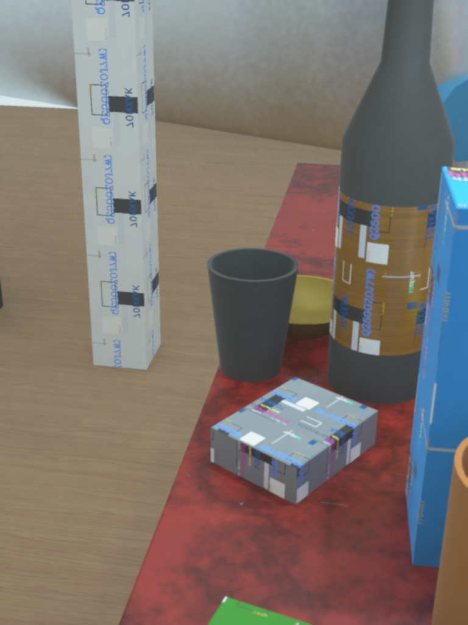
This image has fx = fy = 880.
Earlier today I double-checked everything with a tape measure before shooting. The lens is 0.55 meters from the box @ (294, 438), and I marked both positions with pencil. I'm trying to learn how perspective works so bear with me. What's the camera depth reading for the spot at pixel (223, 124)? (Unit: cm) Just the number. 461.3
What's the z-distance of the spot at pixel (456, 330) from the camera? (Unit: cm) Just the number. 42.4
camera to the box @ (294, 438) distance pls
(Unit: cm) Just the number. 55
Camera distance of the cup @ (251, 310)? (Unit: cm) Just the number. 63.7
